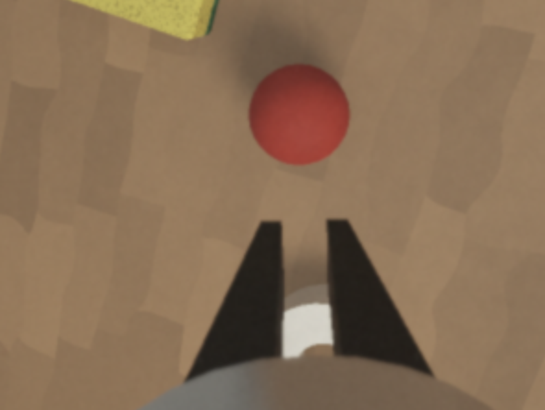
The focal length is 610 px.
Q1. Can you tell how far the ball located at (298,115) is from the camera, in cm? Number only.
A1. 23.2

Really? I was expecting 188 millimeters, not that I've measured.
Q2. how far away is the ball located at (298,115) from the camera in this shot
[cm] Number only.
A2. 23.2

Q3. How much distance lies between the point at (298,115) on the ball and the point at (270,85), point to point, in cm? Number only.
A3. 1.8

